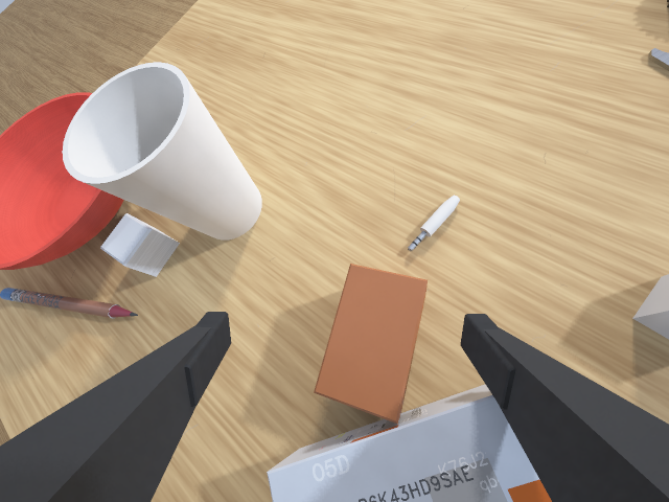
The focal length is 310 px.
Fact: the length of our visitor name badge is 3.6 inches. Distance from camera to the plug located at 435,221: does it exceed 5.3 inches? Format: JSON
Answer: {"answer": true}
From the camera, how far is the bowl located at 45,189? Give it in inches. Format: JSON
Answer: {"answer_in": 10.6}
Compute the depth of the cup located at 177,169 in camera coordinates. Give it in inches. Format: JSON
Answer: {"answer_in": 5.4}
